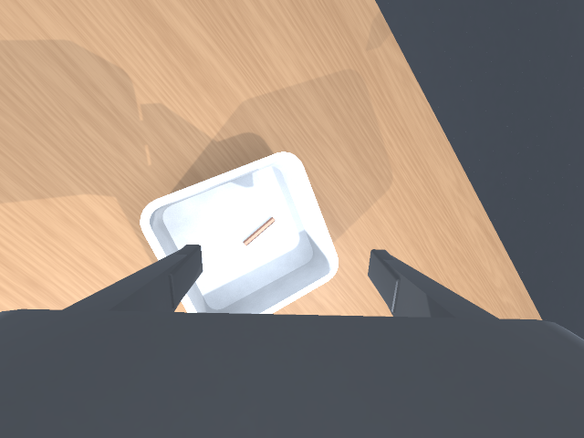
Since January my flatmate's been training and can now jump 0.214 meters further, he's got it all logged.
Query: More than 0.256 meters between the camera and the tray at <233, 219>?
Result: no
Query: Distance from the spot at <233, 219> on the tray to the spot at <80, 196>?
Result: roughly 0.117 meters
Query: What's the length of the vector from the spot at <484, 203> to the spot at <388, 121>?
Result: roughly 1.337 meters
